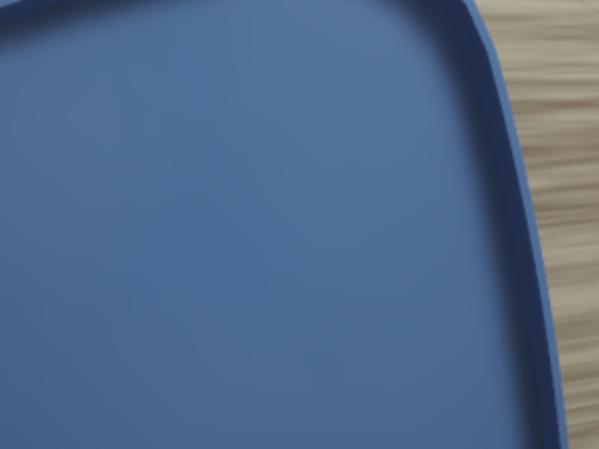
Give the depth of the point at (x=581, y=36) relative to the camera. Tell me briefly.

Somewhere near 174 mm.

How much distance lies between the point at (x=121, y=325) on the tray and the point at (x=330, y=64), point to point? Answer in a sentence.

The distance is about 81 mm.

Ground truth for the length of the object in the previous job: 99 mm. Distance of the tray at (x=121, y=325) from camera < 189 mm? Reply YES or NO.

YES

